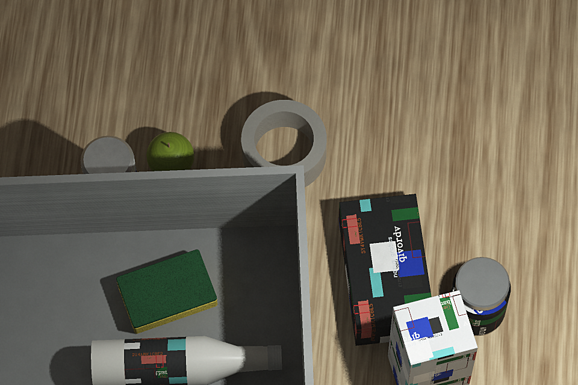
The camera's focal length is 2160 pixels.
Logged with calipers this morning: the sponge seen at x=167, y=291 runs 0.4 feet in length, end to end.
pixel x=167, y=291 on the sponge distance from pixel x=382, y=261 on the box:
1 foot
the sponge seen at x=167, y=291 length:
0.4 feet
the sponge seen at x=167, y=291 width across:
0.3 feet
